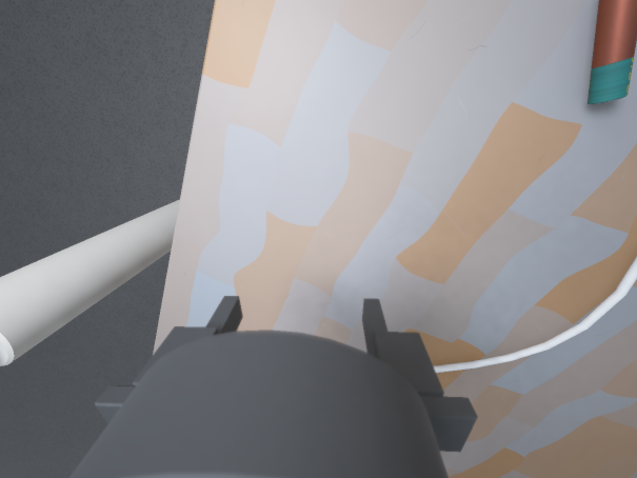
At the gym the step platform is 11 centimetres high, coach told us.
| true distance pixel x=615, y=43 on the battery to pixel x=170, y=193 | 108.2 centimetres. |
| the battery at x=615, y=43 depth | 11.7 centimetres. |
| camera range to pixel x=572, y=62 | 13.2 centimetres. |
